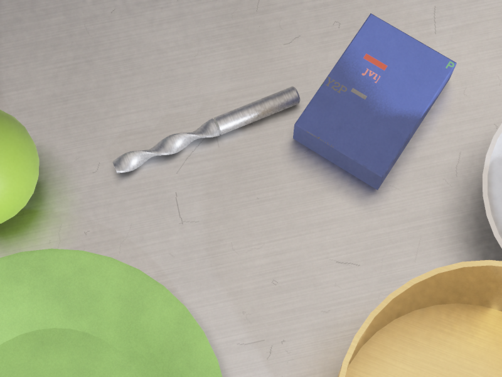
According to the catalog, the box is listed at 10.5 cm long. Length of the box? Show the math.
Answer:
Actual size ≈ 10.5 cm (as stated)
Answer: 10.5 cm
